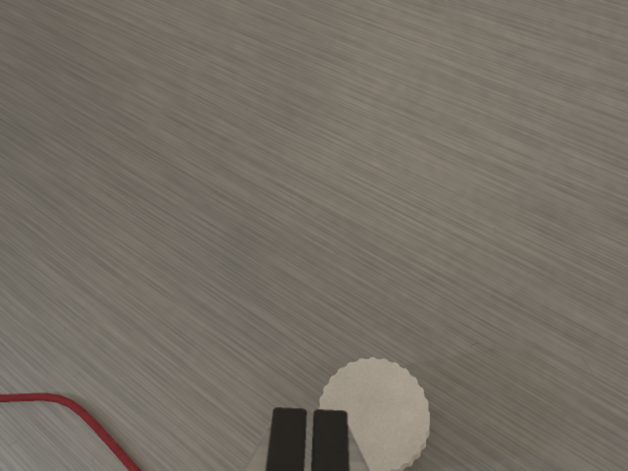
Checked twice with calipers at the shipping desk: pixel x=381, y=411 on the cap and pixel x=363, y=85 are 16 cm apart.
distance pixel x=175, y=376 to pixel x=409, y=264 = 10.8 cm
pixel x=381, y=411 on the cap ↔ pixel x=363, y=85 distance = 16 cm
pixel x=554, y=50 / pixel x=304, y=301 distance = 16.8 cm
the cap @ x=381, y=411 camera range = 18.4 cm
